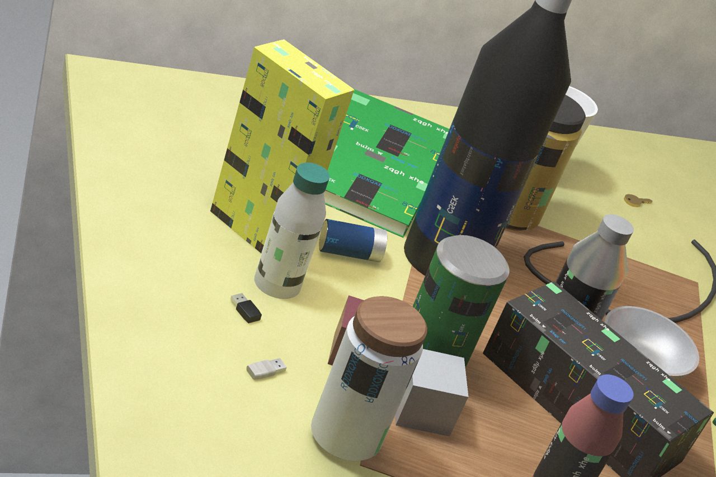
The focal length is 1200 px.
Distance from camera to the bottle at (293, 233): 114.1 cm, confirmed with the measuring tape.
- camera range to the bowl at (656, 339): 129.4 cm.
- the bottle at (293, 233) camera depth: 114.1 cm.
